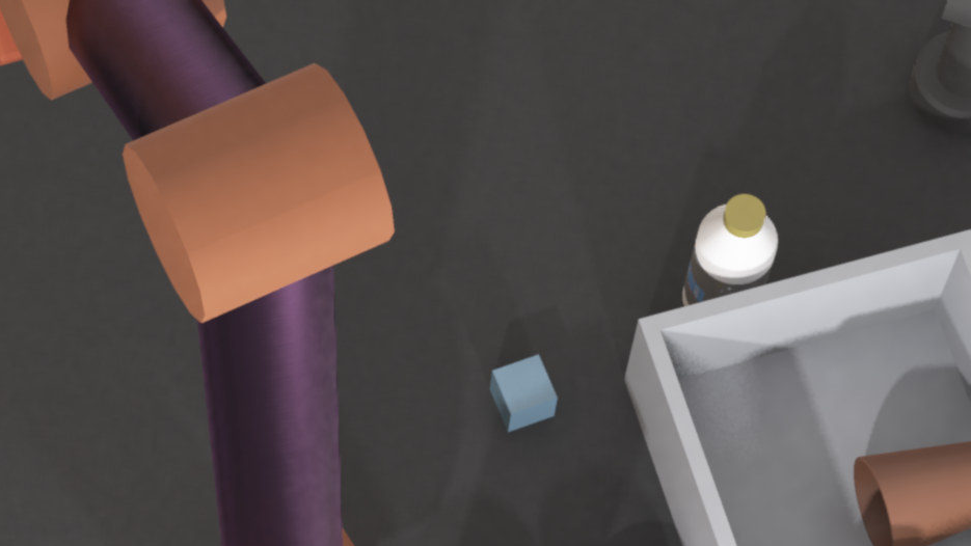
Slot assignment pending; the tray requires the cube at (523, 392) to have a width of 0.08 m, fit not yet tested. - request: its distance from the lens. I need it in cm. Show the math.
Real size ≈ 4.4 cm
Edges: (495, 403), (549, 383)
Size in pixels = √((549 - 495)² + (403 - 383)²) = 58 px
Focal length ≈ 3750 px
Distance from the camera = focal length × real size / size in pixels = 3750 × 4.4 / 58 = 284.5 cm
